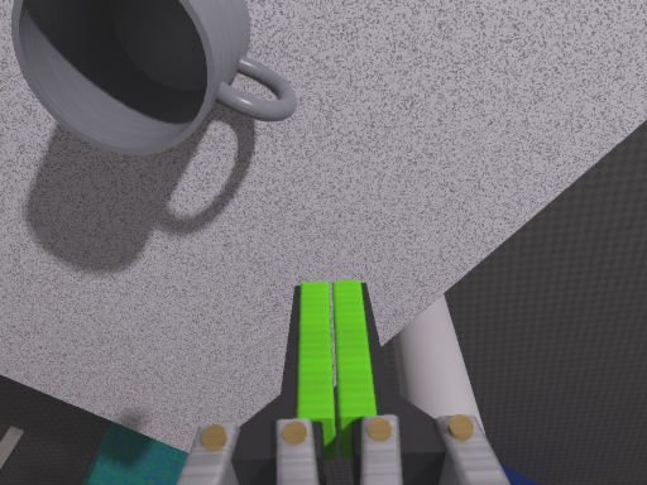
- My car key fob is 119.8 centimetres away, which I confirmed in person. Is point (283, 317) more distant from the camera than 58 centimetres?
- no
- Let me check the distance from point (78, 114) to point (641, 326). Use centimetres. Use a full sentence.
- The Euclidean distance from point (78, 114) to point (641, 326) measures 182 centimetres.
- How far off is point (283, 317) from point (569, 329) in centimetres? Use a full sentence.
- The 3D distance between point (569, 329) and point (283, 317) comes to 147.8 centimetres.
